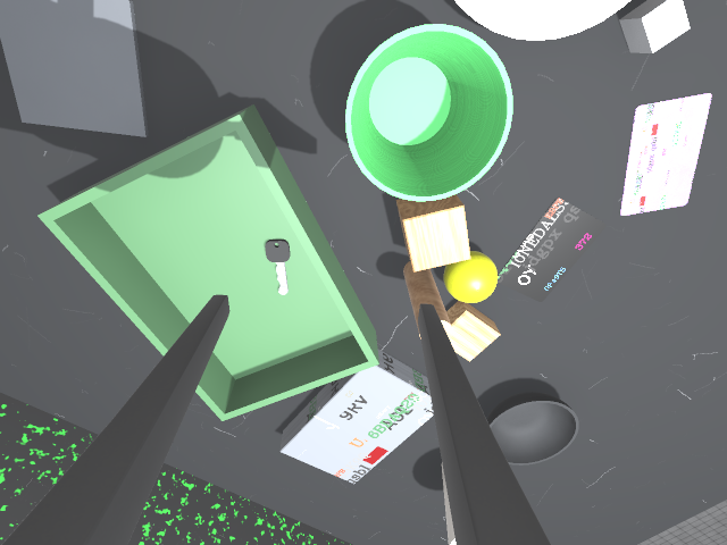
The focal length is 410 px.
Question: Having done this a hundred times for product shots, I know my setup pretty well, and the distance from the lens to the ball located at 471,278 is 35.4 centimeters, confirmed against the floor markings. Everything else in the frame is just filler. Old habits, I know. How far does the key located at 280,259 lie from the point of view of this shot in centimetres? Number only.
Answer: 37.9

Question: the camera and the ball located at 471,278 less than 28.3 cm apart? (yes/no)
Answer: No.

